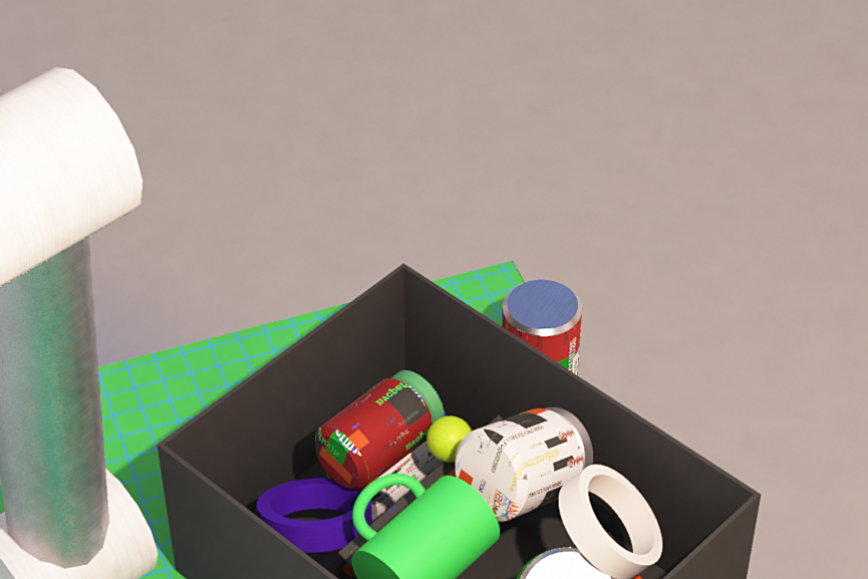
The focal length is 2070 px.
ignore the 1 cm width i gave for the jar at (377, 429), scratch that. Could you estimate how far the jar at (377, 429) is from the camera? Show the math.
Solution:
Actual size: about 6.4 cm
Edge pixels: (356, 400), (402, 458)
Size in the image = sqrt((402 - 356)^2 + (458 - 400)^2) = 74 px
Depth = focal length * actual size / size in the image = 2070 * 6.4 / 74 = 179.0 cm
